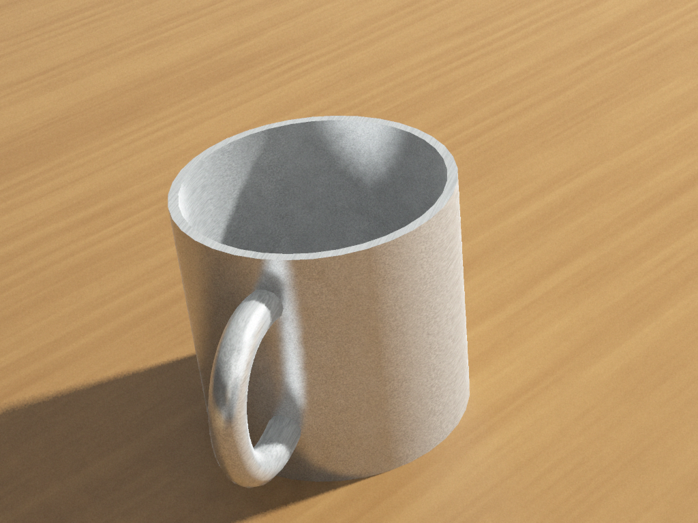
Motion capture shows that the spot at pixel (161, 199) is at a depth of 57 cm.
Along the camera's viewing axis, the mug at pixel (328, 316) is 38 cm out.
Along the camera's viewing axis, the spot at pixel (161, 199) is 57 cm out.
